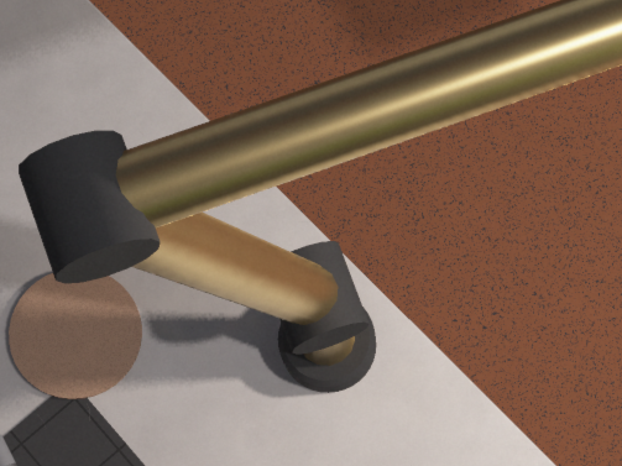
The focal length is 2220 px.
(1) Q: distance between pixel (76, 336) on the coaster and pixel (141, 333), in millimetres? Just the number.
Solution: 50
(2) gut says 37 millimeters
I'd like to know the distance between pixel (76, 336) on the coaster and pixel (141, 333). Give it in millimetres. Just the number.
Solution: 50
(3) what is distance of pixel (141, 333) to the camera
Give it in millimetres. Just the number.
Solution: 1693
